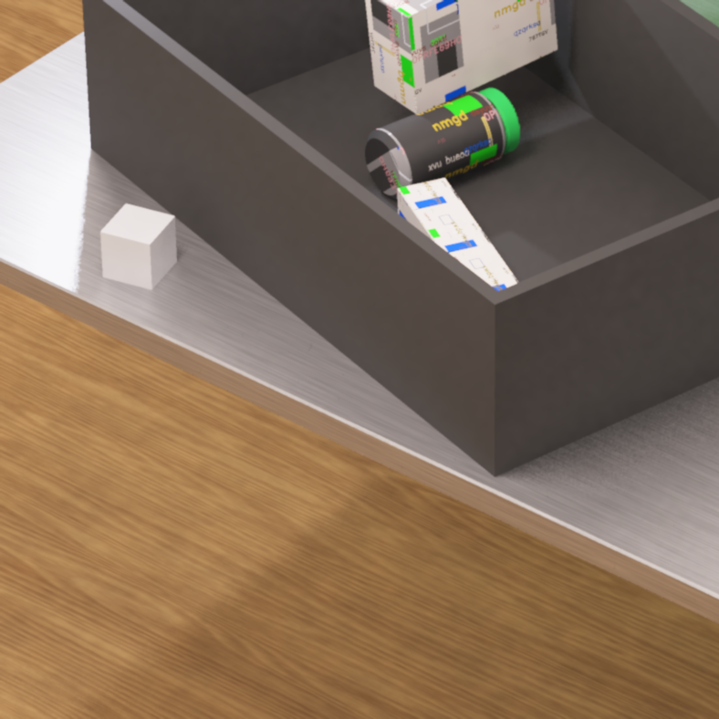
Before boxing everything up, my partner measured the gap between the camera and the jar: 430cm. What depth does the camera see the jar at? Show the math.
Depth ≈ 430.0 cm (from the question)
Answer: 430.0 cm
